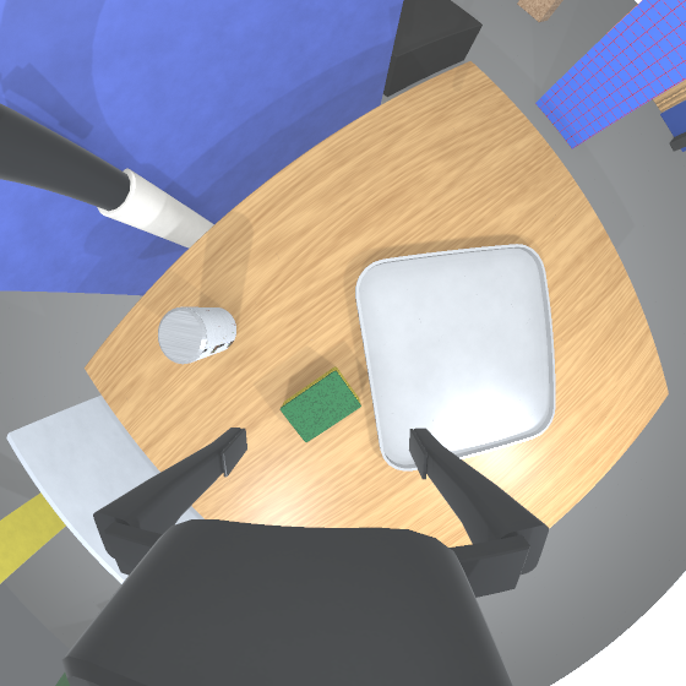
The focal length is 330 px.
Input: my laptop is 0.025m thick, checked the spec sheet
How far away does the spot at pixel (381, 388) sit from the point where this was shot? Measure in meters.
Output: 0.472
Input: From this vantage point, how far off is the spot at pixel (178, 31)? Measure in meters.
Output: 0.245
